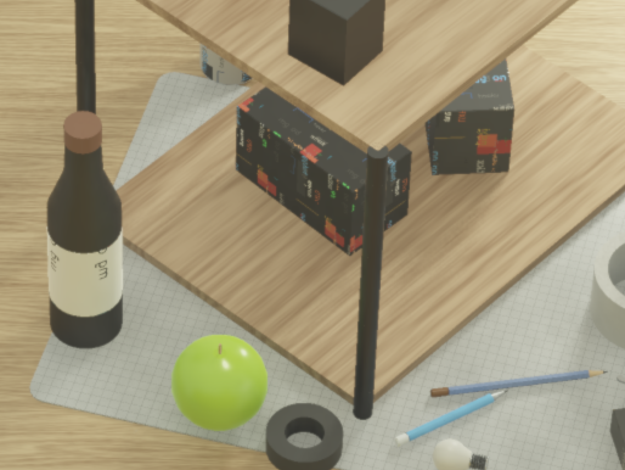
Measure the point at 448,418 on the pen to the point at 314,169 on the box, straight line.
0.24 meters.
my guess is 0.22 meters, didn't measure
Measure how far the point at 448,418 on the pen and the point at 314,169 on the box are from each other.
0.24 meters.
